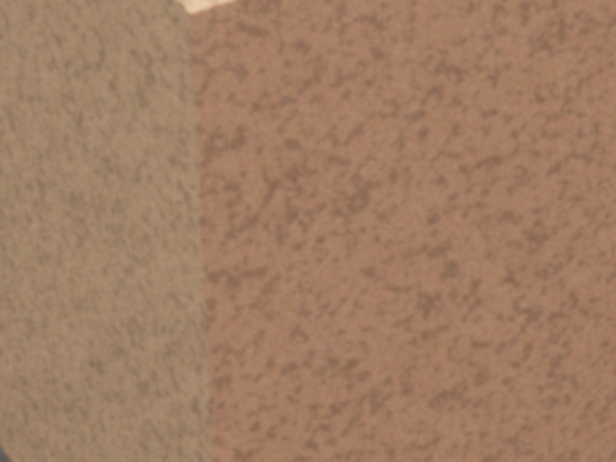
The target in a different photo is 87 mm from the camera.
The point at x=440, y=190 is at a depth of 427 mm.
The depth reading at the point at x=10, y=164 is 499 mm.
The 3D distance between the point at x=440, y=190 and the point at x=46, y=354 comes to 137 mm.
